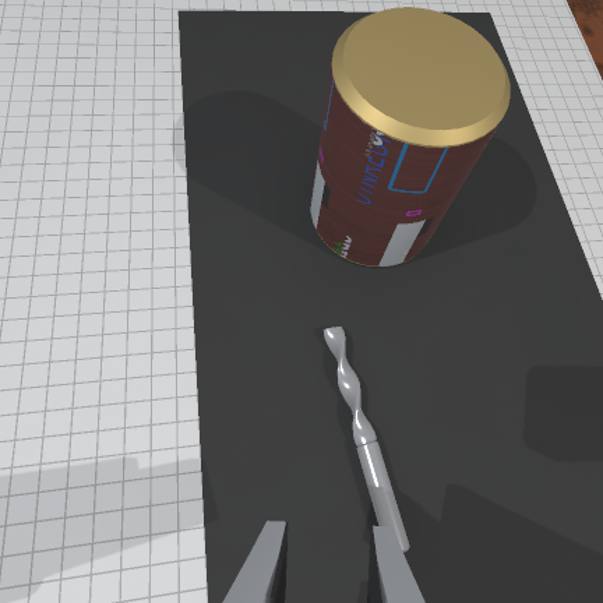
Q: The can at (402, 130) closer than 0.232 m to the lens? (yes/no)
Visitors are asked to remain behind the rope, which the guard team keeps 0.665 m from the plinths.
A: yes
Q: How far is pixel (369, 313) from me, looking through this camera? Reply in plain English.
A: Roughly 0.271 m from the viewpoint.
